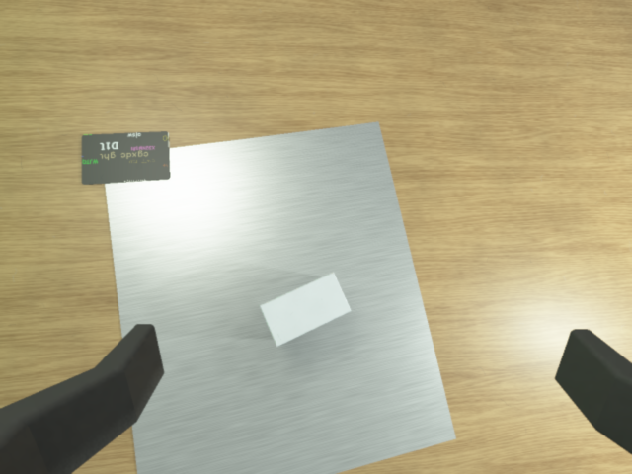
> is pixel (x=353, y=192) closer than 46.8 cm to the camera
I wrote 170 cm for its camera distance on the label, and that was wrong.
Yes.
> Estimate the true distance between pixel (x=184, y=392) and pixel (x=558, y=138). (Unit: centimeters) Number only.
51.5
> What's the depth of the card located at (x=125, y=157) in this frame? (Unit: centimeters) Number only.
37
